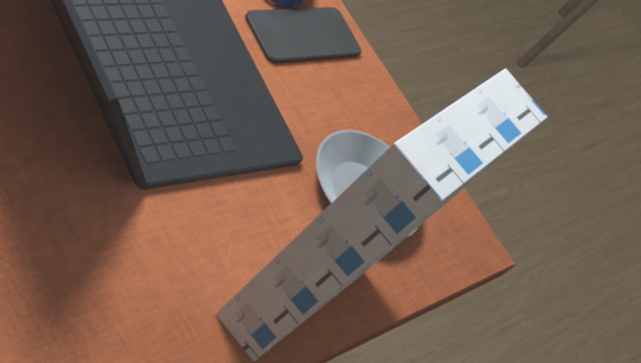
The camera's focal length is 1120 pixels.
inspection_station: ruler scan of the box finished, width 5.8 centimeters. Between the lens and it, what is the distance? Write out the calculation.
Actual span = 5.8 cm (as stated)
Edge pixels: (353, 183), (402, 240)
Span in pixels = √((402 - 353)² + (240 - 183)²) = 75 px
Depth = focal length × actual span / span in pixels = 1120 × 5.8 / 75 = 86.6 cm
